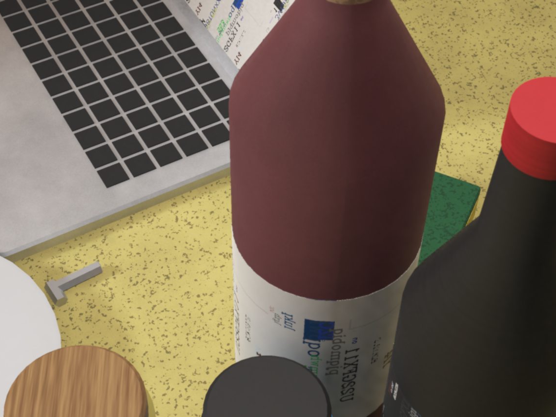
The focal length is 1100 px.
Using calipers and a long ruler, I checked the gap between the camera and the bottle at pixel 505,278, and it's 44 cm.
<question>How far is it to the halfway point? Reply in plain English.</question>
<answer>That comes to 22 cm.</answer>
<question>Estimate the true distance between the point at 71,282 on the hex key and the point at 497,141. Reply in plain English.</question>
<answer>The straight-line distance between the point at 71,282 on the hex key and the point at 497,141 is 34.4 cm.</answer>
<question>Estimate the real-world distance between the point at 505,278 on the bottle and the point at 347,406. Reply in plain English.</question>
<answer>In the real scene, the point at 505,278 on the bottle and the point at 347,406 are separated by 20.8 cm, point to point.</answer>
